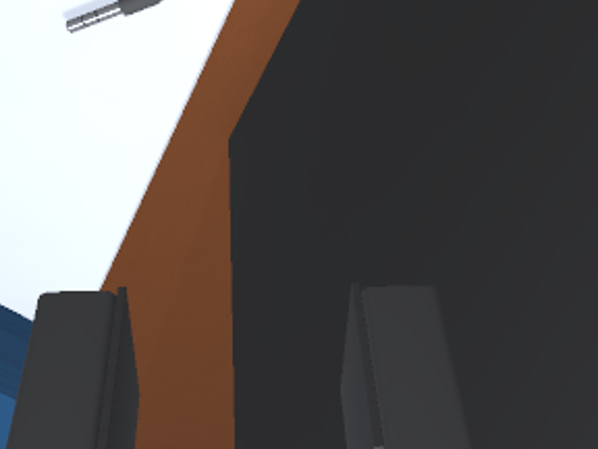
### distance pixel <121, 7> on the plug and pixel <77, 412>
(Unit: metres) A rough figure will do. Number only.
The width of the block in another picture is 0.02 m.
0.36

